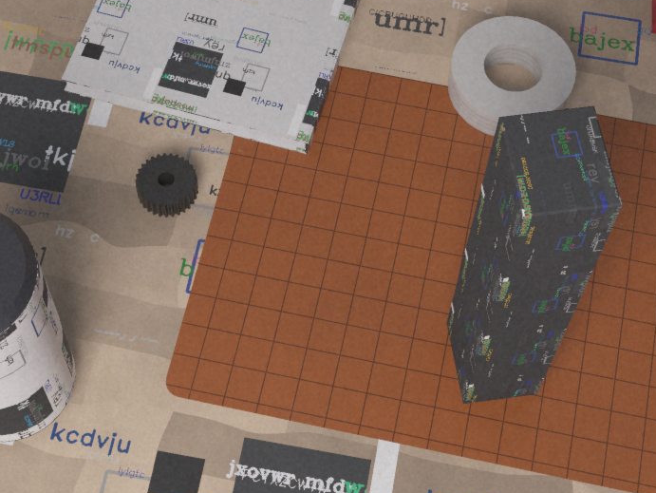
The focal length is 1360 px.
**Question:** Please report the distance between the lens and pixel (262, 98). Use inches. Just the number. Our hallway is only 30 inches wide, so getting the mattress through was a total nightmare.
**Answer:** 28.7

